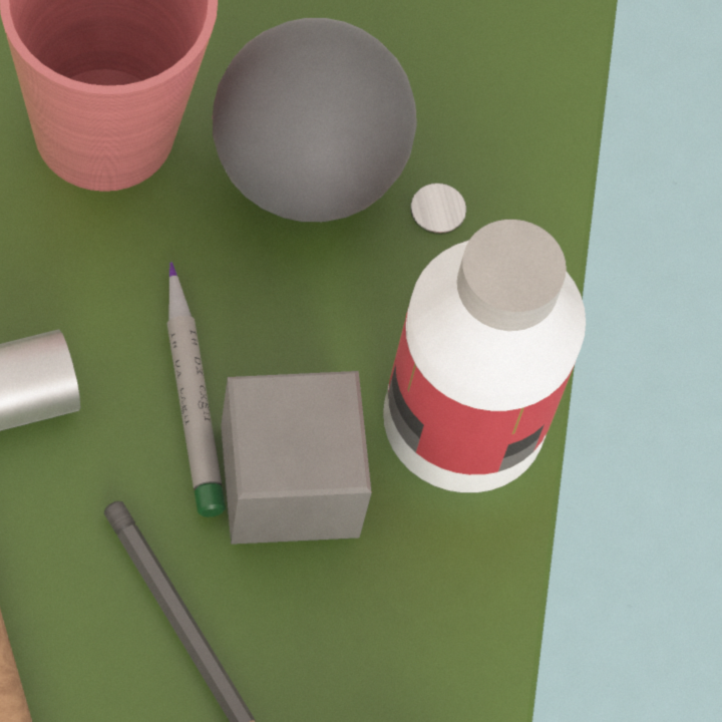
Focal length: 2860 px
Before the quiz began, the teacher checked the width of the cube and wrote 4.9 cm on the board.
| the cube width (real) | 4.9 cm. |
